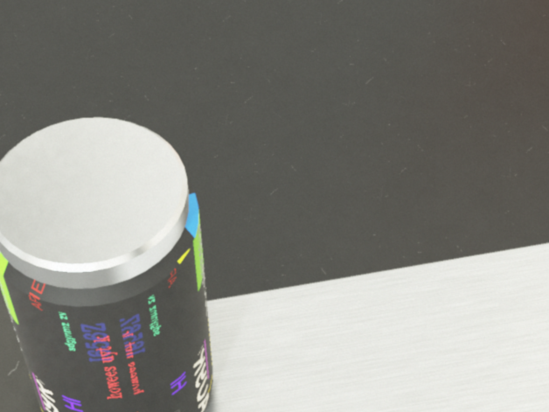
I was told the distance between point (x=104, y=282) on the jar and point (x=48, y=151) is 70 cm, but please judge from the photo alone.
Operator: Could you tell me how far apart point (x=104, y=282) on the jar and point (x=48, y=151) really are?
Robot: 6.6 cm.
